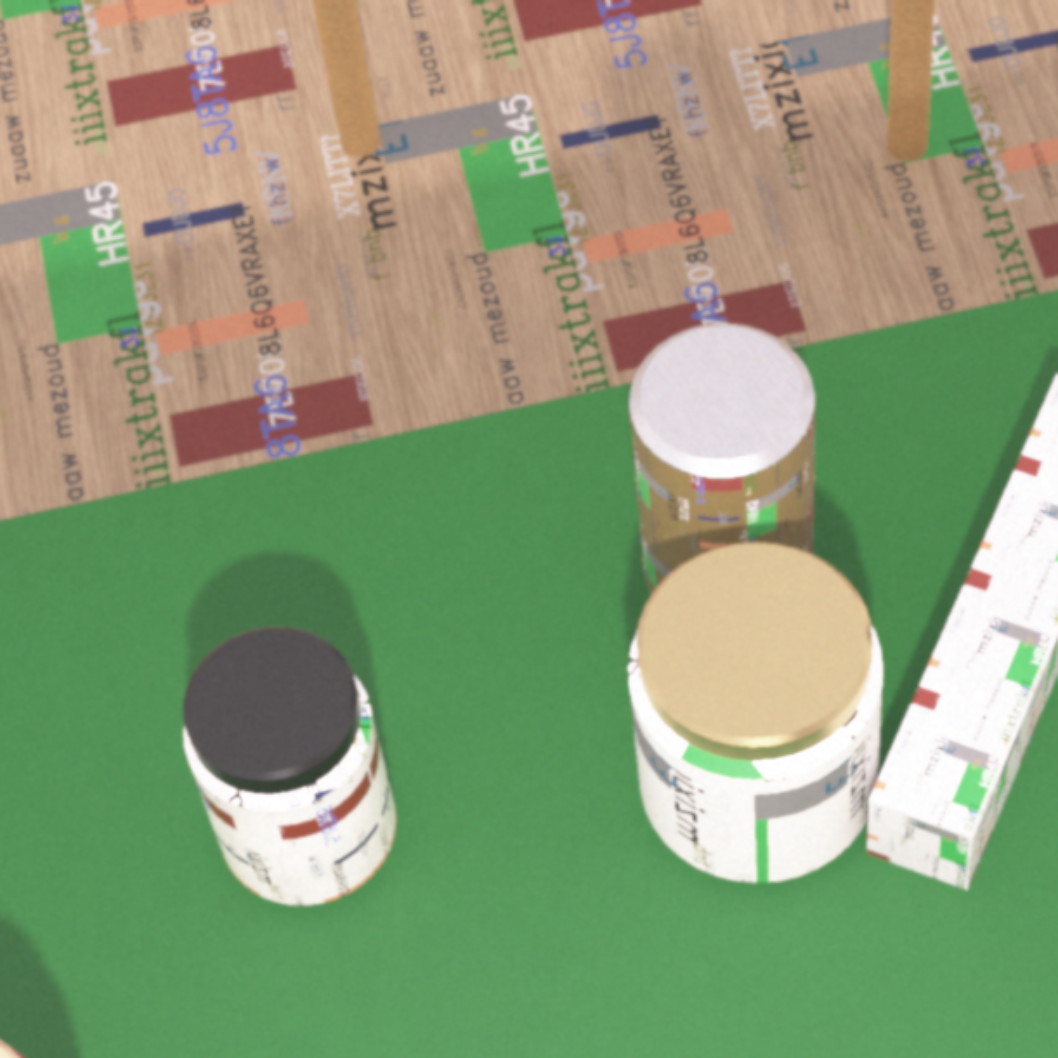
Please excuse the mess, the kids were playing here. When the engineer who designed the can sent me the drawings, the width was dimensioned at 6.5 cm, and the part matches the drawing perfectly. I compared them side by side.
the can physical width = 6.5 cm
